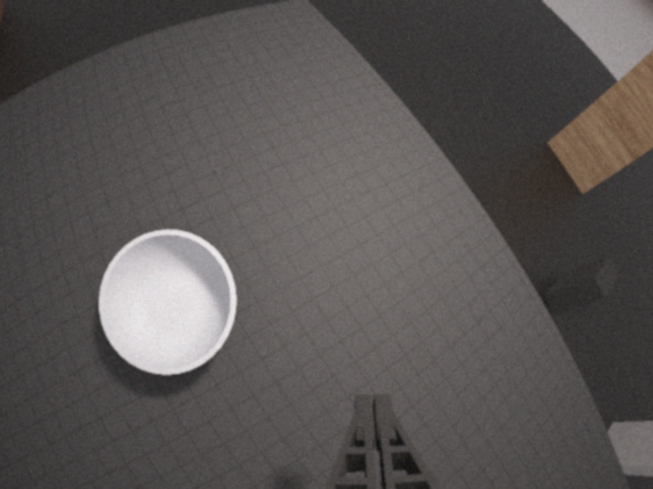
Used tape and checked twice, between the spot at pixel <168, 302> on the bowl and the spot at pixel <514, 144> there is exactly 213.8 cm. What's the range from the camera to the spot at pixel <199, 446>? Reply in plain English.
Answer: Measured from the camera, the spot at pixel <199, 446> is 21.6 cm away.
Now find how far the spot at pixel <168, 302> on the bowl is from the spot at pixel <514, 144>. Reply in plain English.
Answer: From the spot at pixel <168, 302> on the bowl to the spot at pixel <514, 144> it is 213.8 cm.
